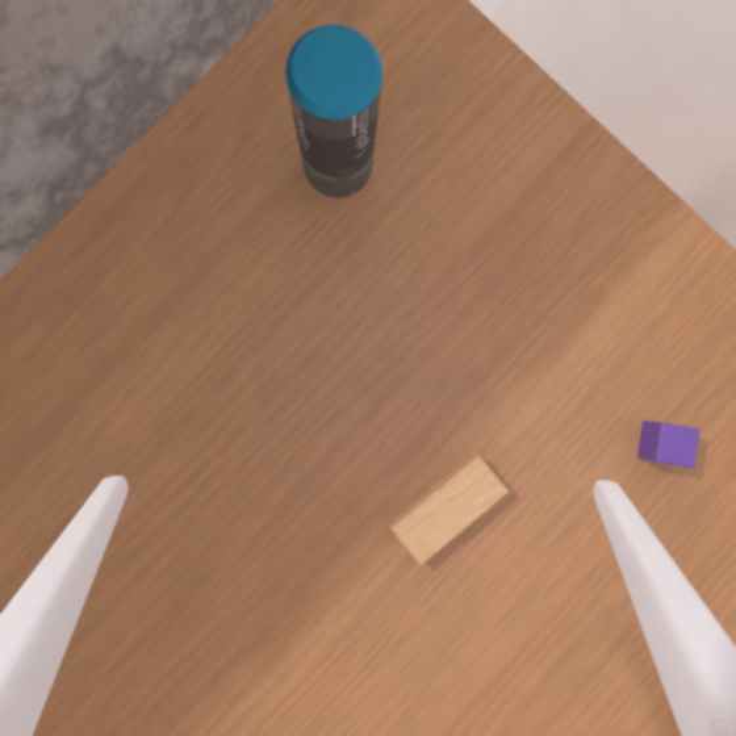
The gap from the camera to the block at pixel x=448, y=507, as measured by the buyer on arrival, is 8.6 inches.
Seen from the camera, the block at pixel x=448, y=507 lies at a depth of 8.6 inches.
